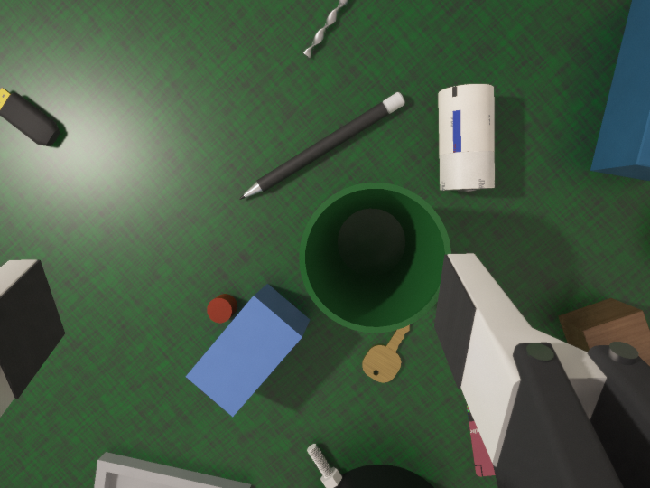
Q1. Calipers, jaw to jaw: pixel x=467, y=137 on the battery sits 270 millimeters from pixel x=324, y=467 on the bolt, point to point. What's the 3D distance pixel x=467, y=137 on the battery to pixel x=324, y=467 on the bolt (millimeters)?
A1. 270 millimeters.

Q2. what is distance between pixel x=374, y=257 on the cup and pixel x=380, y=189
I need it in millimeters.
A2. ~108 millimeters.

